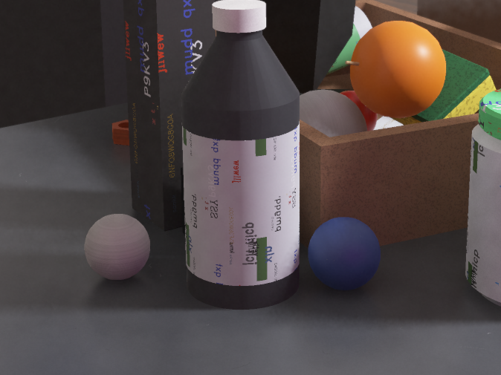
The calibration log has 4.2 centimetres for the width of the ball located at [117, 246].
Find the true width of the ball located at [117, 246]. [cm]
4.2 centimetres
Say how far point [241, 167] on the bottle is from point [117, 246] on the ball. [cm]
Roughly 10.6 centimetres
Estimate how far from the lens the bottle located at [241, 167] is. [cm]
Roughly 64.2 centimetres
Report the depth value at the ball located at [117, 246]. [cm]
Roughly 68.7 centimetres
